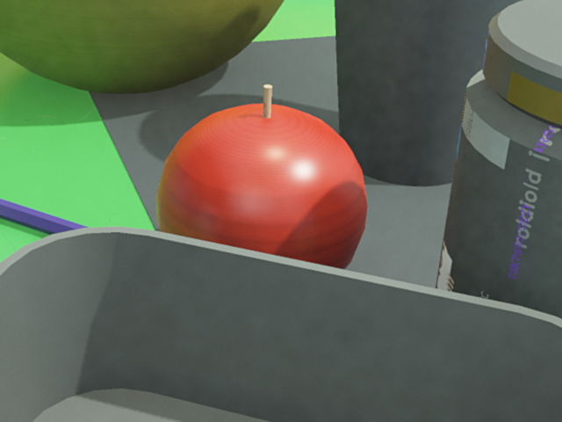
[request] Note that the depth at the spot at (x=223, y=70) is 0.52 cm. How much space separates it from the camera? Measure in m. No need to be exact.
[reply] It looks closer to 0.52 m, so I'd double-check that 0.52 cm.
